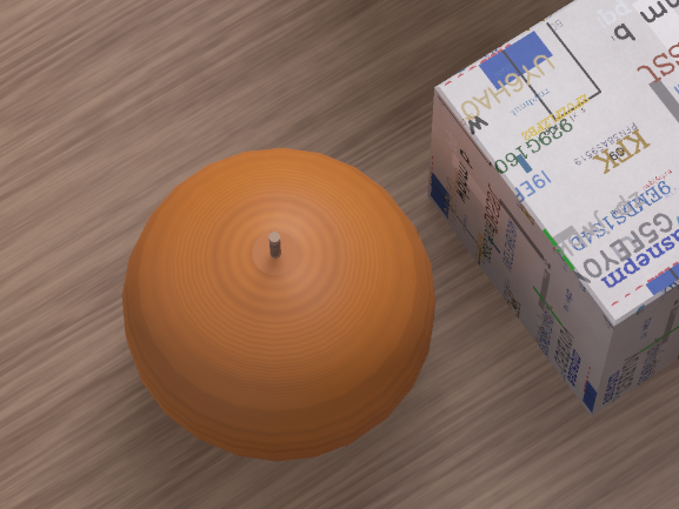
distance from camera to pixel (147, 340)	65.6 cm
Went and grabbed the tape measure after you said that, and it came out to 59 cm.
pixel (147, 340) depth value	59 cm
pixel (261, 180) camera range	58.9 cm
